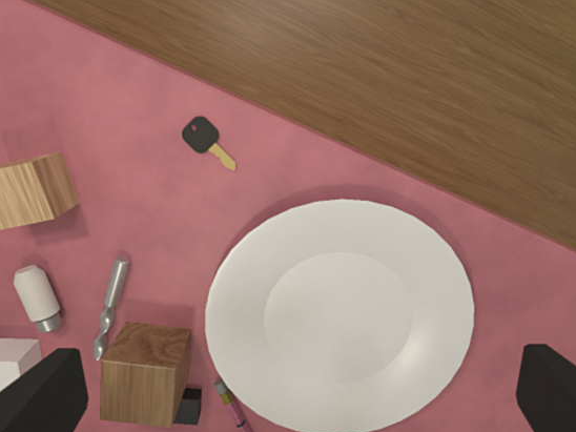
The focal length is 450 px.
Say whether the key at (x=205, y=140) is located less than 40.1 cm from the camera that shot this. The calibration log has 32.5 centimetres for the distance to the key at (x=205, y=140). yes
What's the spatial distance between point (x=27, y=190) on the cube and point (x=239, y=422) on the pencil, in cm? ~25.2 cm
